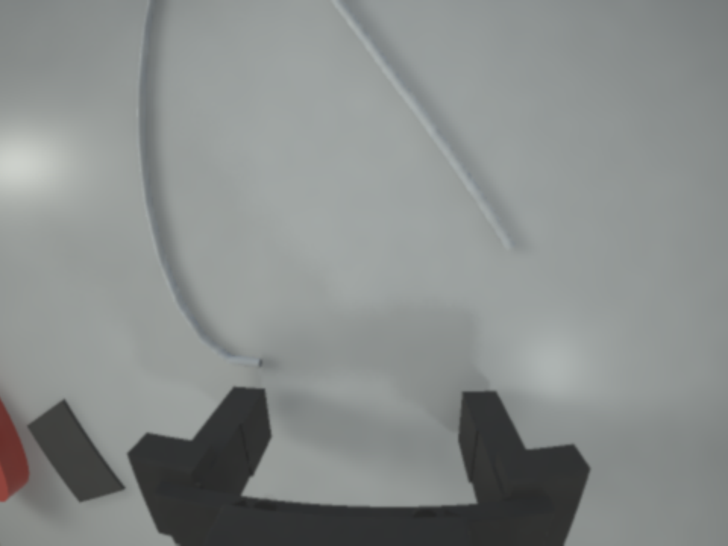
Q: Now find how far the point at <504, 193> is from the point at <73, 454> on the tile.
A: About 247 millimetres.
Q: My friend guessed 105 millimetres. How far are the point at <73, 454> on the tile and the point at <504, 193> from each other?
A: About 247 millimetres.
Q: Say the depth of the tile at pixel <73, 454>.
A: About 163 millimetres.
